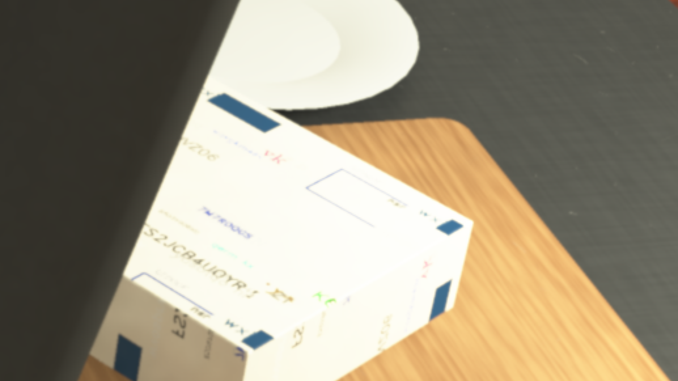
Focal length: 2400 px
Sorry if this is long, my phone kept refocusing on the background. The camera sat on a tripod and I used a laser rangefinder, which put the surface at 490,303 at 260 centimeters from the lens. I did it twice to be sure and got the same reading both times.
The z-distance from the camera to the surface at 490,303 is 260 centimeters.
